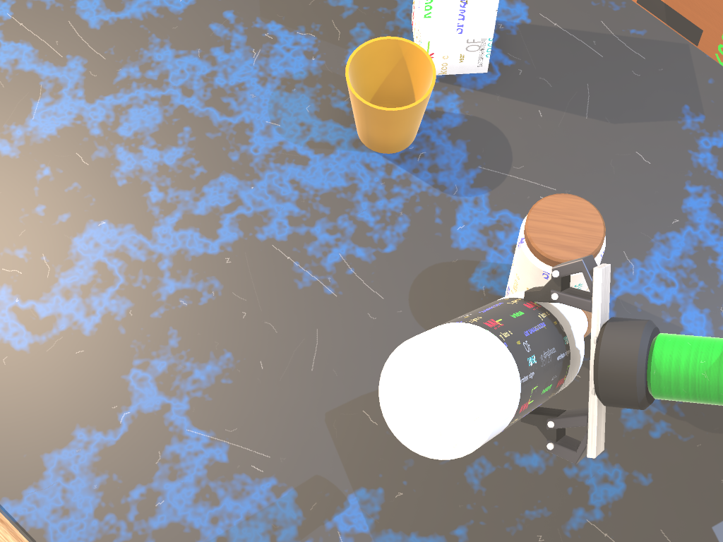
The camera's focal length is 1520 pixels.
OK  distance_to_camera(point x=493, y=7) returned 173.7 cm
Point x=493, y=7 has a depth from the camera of 173.7 cm.
